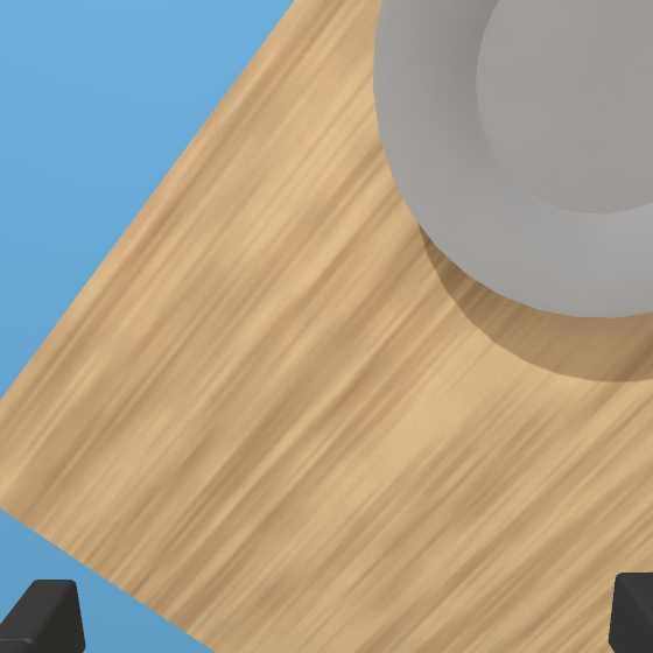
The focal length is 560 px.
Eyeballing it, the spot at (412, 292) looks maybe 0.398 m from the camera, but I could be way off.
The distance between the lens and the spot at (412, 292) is 0.212 m.
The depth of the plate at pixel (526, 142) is 0.196 m.
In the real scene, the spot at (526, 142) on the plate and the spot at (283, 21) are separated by 0.093 m, point to point.
